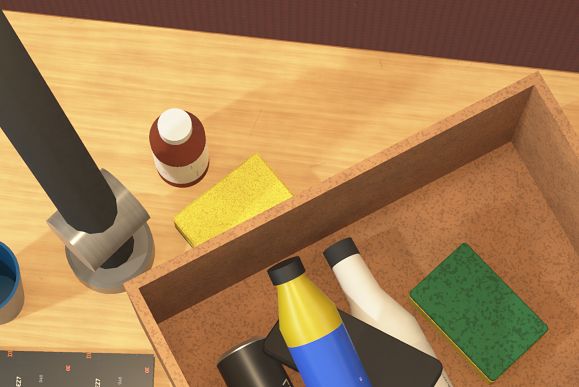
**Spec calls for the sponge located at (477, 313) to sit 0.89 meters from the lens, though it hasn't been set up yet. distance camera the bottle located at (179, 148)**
About 1.57 meters.

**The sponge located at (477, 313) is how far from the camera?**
About 1.59 meters.

